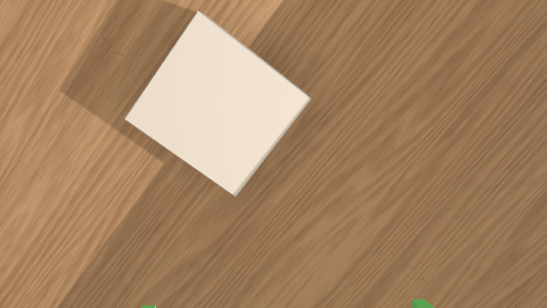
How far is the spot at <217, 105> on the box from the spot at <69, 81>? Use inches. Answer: 4.9 in
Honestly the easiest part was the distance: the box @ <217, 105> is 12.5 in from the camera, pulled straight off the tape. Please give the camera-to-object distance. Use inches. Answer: 12.5 in
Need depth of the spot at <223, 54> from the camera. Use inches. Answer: 12.2 in
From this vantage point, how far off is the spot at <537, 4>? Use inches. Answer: 13.4 in
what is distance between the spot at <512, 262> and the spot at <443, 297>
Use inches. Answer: 2.8 in
